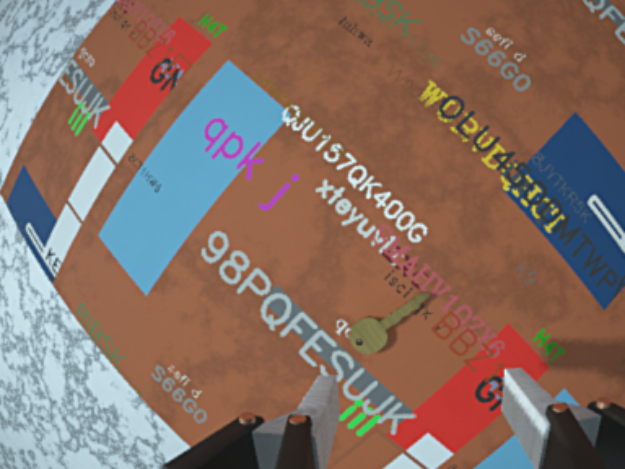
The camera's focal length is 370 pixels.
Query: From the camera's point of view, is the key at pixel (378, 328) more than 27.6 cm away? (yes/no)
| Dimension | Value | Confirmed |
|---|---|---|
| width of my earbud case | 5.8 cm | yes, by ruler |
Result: No.
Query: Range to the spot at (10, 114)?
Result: 122.5 cm.
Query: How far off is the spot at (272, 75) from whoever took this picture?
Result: 21 cm.
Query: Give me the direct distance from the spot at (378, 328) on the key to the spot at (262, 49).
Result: 17.8 cm.
